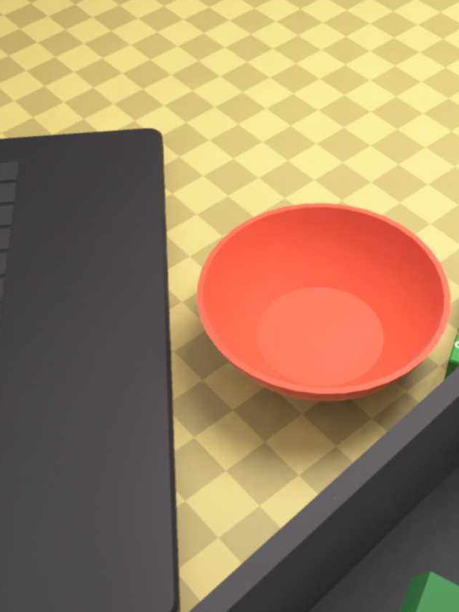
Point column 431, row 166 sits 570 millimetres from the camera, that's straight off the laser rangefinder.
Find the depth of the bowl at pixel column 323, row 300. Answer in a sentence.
The camera is 498 millimetres from the bowl at pixel column 323, row 300.

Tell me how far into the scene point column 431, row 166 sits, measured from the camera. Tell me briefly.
Depth: 570 millimetres.

